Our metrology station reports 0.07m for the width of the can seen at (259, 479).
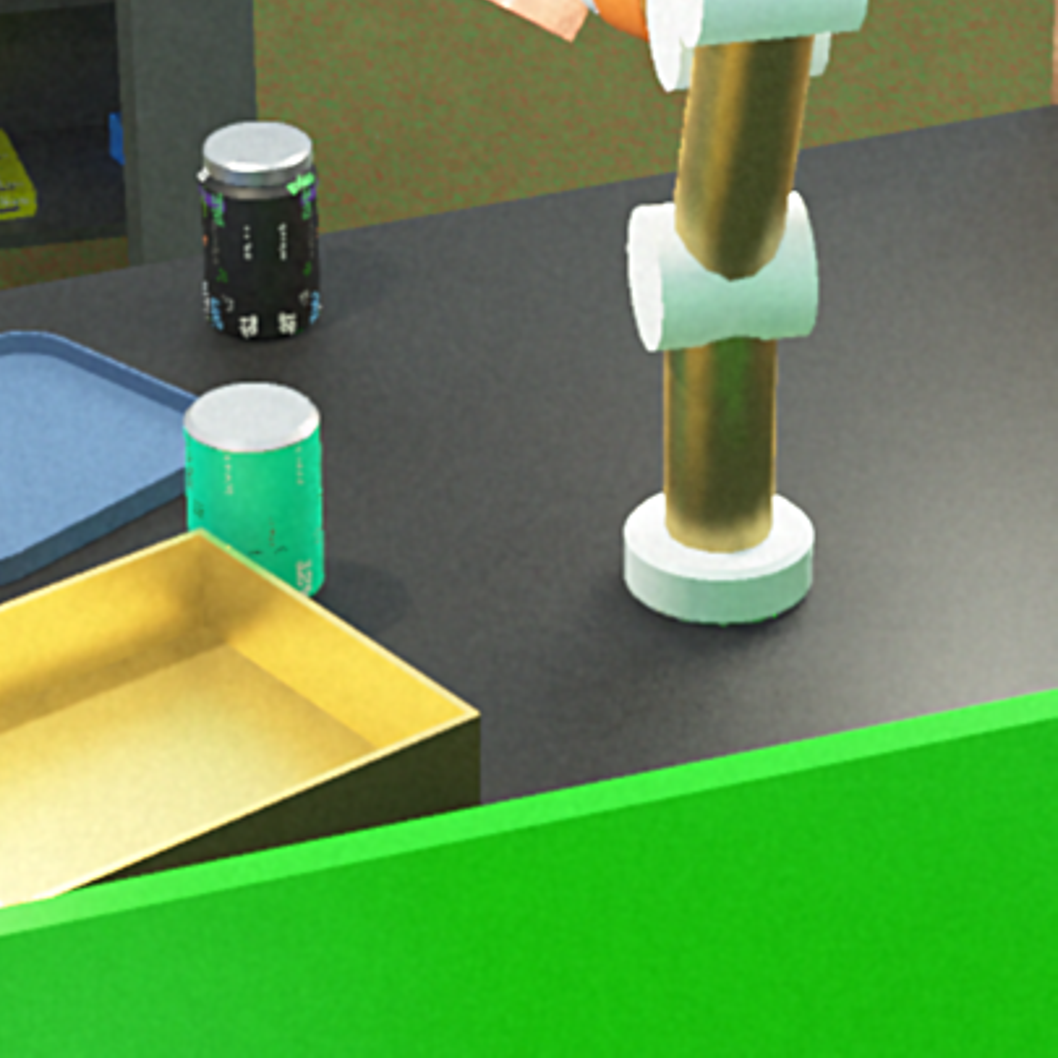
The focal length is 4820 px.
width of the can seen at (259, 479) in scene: 0.07m
